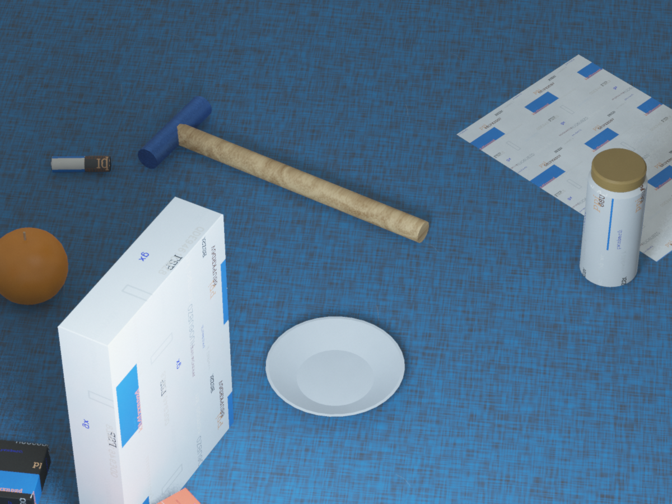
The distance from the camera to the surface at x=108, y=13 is 2.8 meters.
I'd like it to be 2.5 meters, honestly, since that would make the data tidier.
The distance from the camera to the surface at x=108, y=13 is 2.8 meters.
